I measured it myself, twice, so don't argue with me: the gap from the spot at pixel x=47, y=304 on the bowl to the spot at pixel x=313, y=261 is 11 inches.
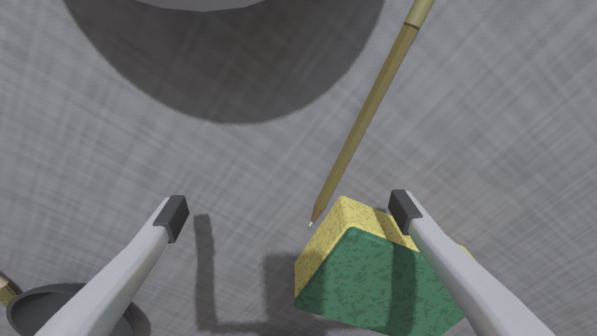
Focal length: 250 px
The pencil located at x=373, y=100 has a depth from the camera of 6 inches.
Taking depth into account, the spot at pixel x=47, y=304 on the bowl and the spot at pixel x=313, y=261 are 11 inches apart.
